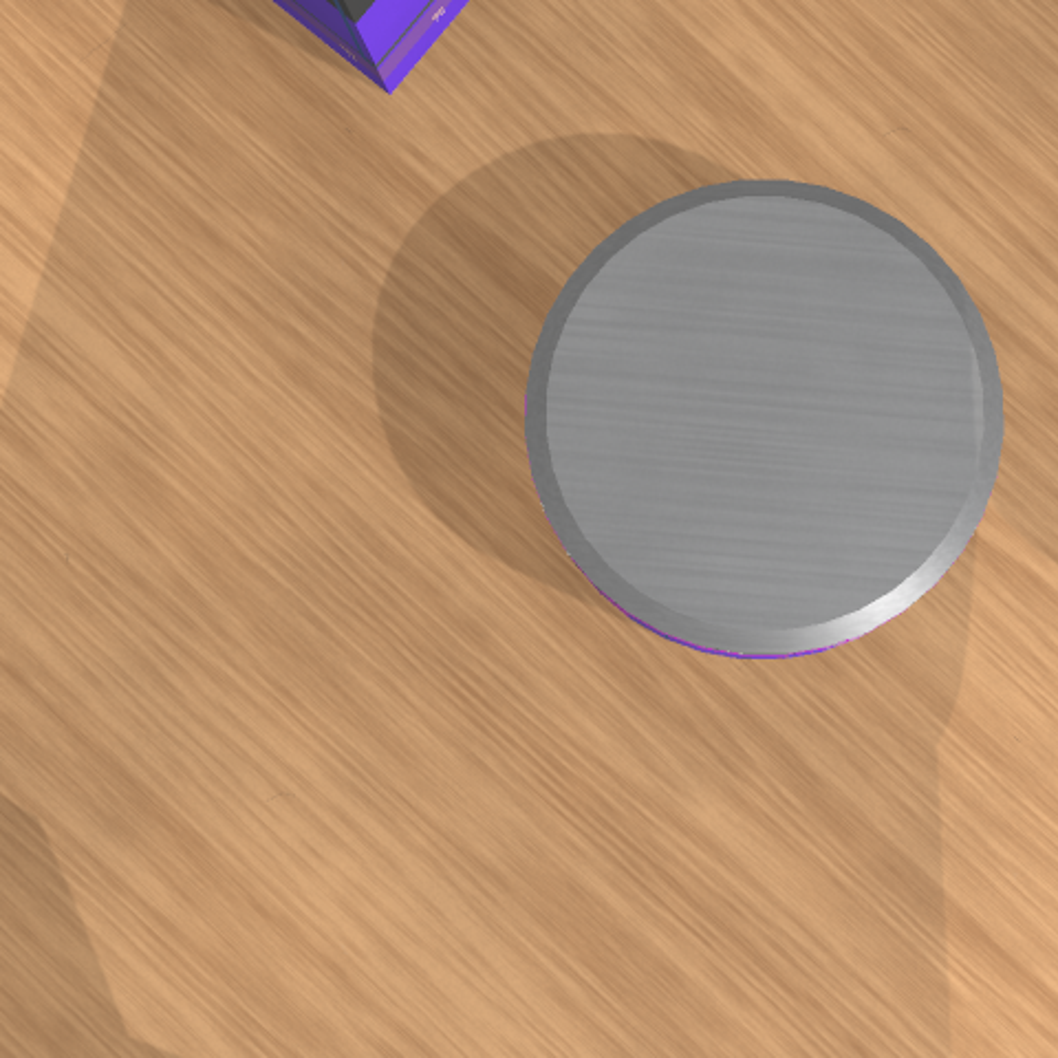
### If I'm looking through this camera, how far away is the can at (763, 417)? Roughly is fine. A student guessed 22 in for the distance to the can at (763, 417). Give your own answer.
16 in

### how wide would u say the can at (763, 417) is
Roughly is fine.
3 in

